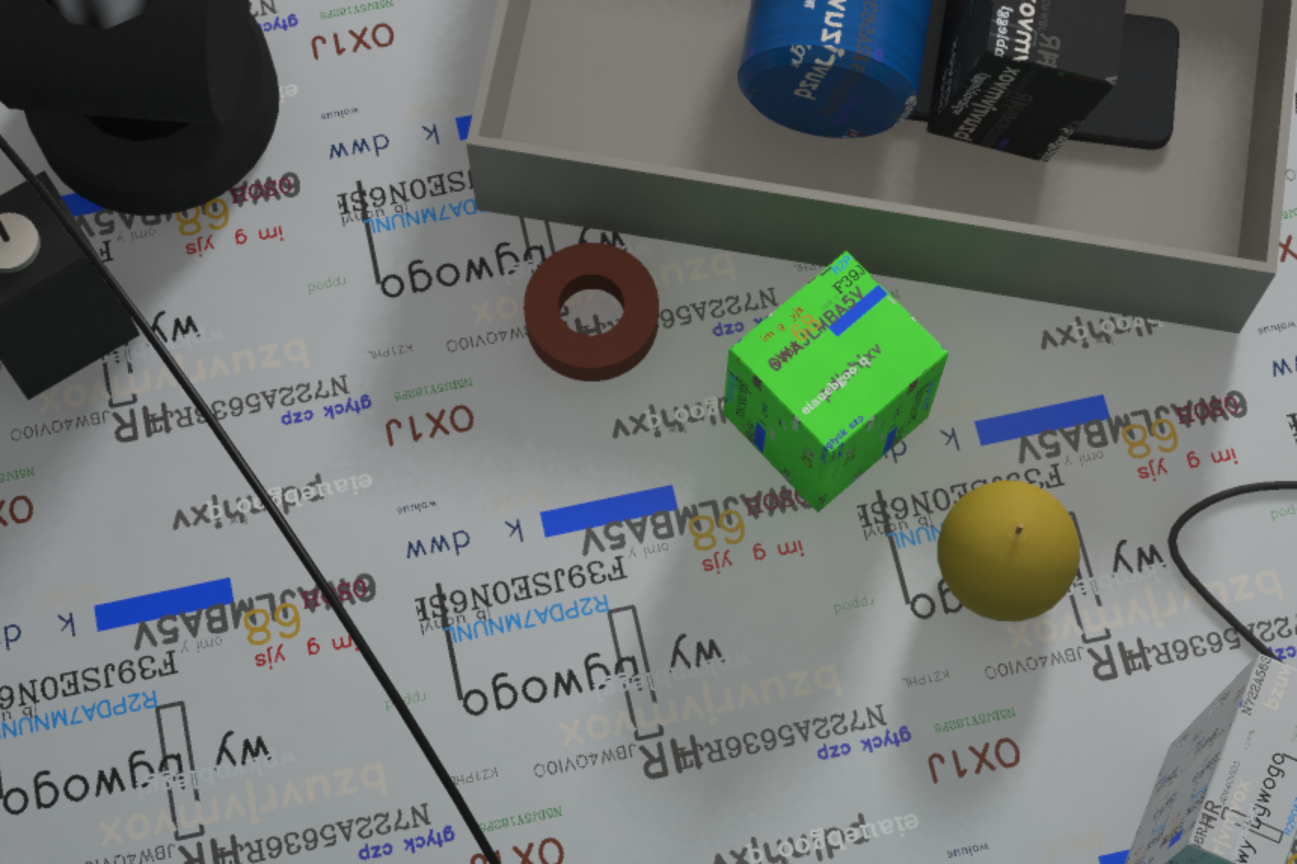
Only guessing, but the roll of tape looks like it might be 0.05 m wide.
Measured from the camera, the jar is 1.15 m away.
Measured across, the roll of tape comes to 0.06 m.
